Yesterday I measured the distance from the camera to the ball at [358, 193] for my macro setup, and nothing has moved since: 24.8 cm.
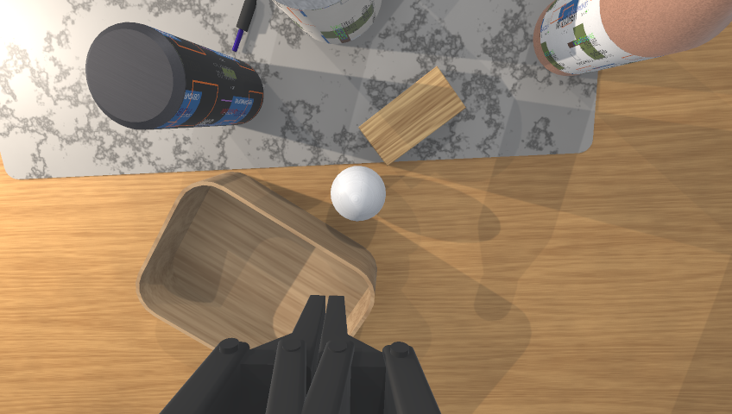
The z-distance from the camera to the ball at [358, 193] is 24.8 cm.
